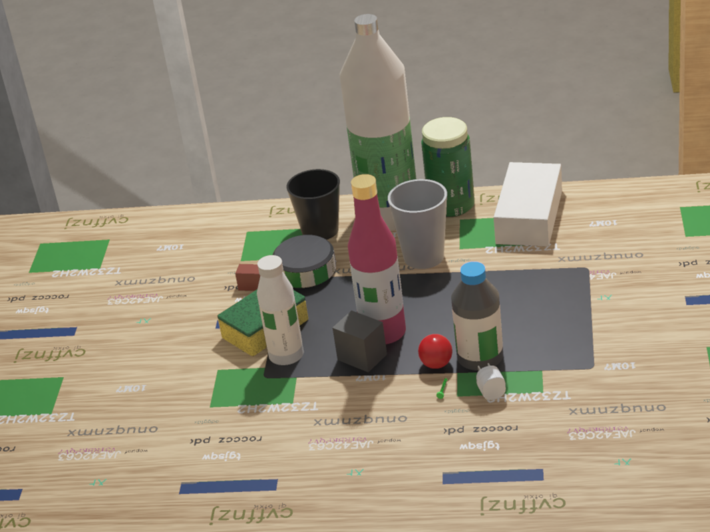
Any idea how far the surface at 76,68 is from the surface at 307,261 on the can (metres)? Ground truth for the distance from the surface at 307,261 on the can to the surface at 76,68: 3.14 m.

3.14

